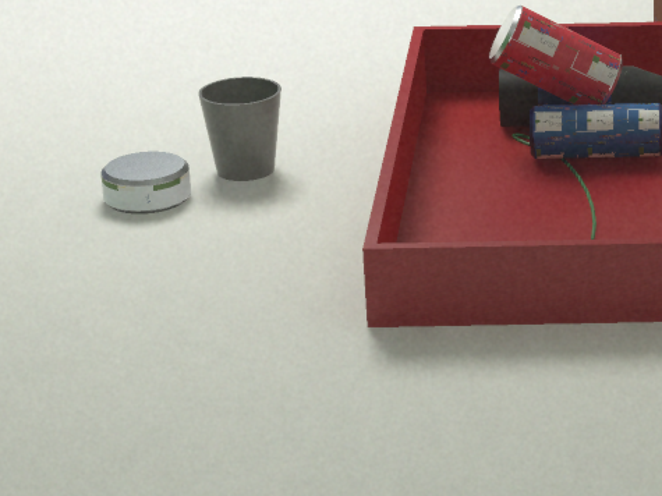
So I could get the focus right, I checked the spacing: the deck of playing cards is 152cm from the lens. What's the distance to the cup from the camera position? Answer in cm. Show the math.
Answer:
Actual span ≈ 6.8 cm
Edge pixels: (206, 128), (276, 128)
Span in pixels = 276 − 206 = 70 px
Focal length ≈ 2750 px
Distance from the camera = focal length × actual span ÷ span in pixels = 2750 × 6.8 ÷ 70 = 267.1 cm
